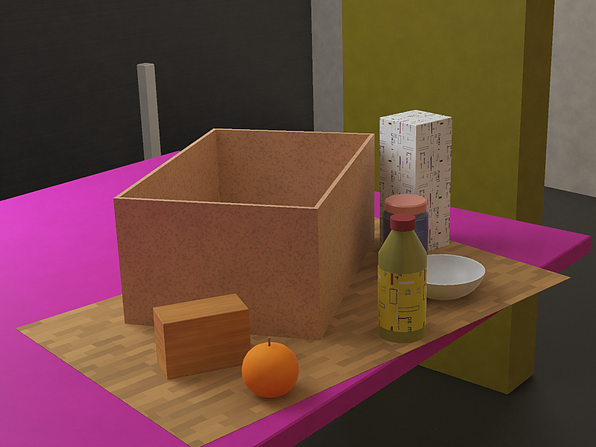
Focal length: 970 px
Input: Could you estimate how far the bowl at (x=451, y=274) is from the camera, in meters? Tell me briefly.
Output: About 1.355 m from the camera.
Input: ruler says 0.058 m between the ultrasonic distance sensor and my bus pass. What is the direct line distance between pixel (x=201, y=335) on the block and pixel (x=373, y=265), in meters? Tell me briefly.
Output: Approximately 0.399 m.
